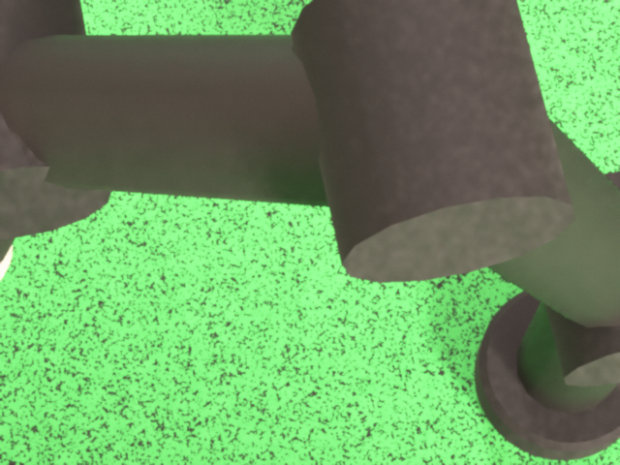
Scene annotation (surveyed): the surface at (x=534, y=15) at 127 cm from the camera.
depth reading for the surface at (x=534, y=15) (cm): 127
